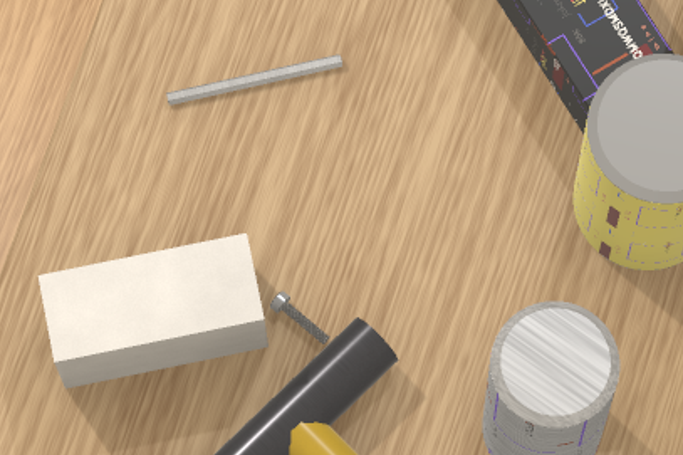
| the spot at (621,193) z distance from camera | 4.7 ft. |
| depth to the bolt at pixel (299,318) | 5 ft. |
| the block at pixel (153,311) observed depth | 4.9 ft. |
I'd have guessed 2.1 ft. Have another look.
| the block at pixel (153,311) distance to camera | 4.9 ft. |
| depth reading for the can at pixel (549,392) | 4.5 ft. |
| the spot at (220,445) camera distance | 5 ft. |
